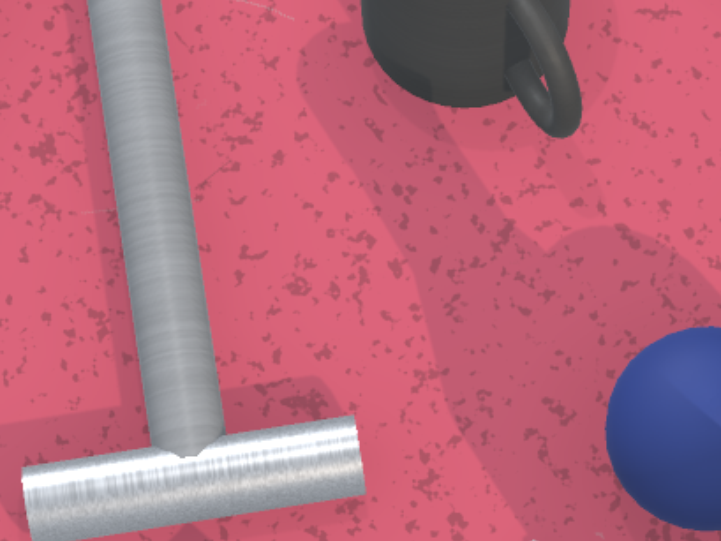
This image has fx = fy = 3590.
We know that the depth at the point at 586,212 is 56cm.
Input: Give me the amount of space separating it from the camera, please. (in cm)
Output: 56
